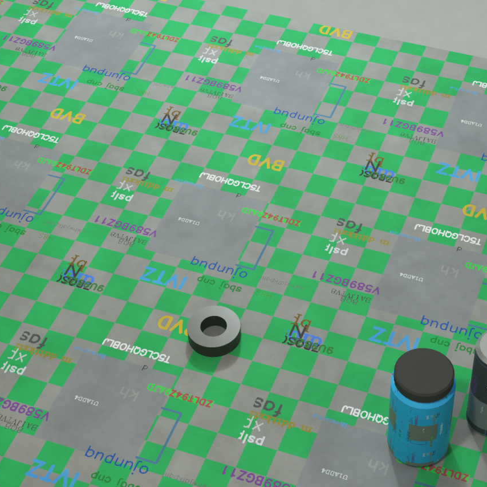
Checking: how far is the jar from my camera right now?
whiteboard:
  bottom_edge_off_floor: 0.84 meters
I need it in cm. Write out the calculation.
True span ≈ 6.6 cm
Endpoints: (389, 403), (452, 411)
Apparent span = √((452 − 389)² + (411 − 403)²) = 64 px
Focal length ≈ 1250 px
Depth = focal length × true span ÷ apparent span = 1250 × 6.6 ÷ 64 = 128.9 cm
